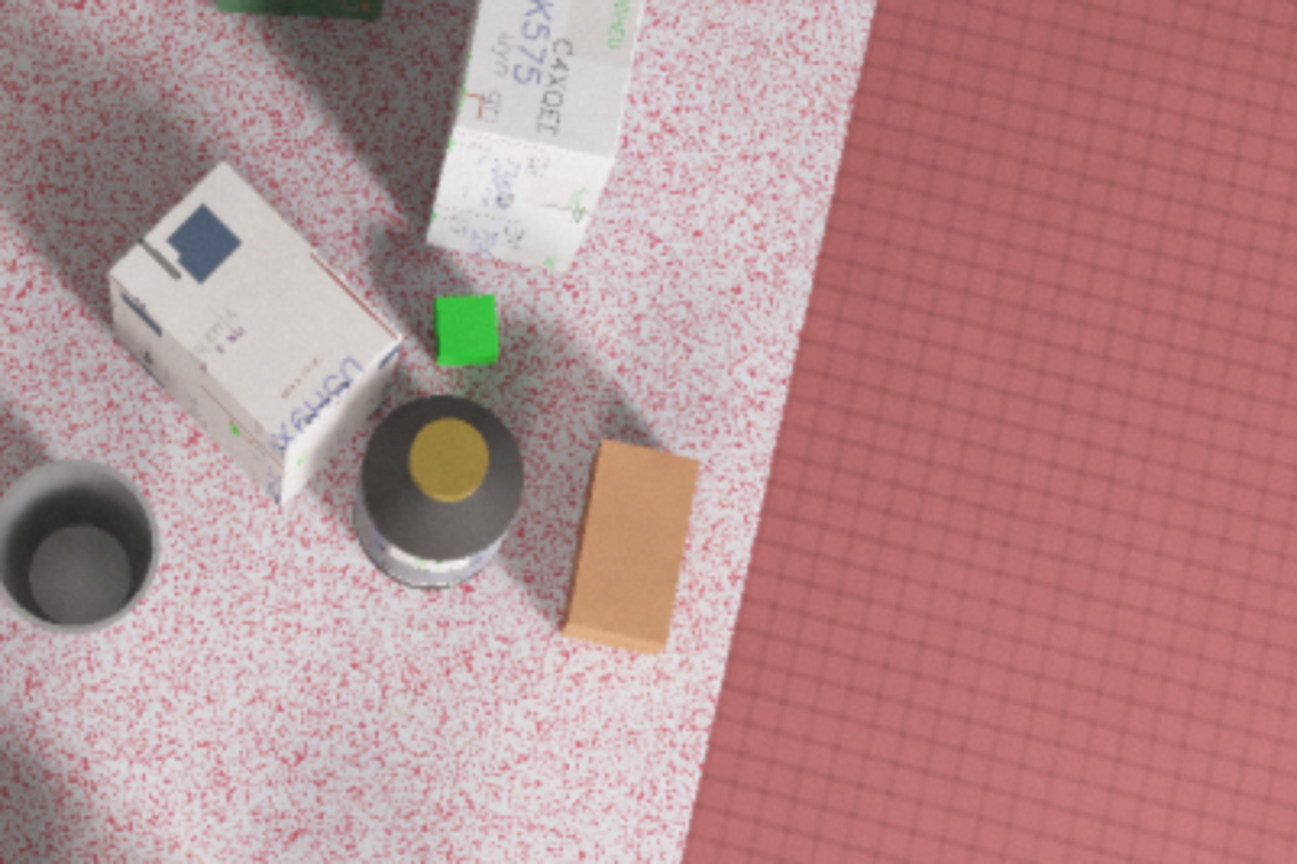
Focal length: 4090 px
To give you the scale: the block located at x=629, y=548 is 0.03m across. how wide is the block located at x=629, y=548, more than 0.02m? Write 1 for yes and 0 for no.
1
